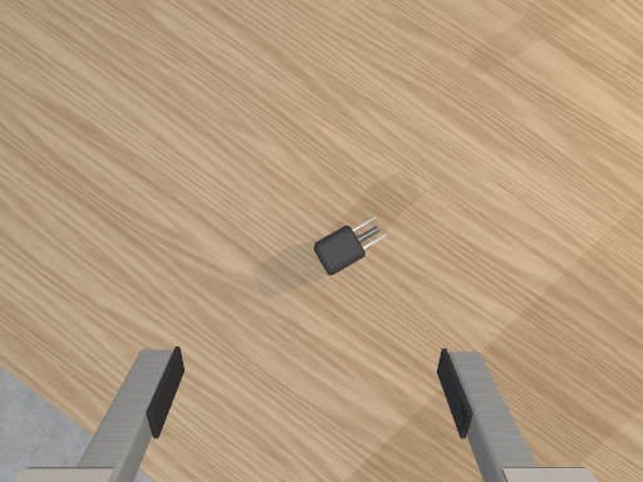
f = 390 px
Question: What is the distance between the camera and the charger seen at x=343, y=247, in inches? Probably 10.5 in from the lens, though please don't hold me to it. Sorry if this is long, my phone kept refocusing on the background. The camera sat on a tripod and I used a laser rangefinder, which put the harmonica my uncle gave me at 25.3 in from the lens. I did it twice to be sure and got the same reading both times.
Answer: 9.2

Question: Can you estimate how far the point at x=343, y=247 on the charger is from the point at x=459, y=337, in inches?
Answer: 4.2

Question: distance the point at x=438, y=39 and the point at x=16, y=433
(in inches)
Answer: 55.6

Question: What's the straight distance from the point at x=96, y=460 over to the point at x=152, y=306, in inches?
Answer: 6.9

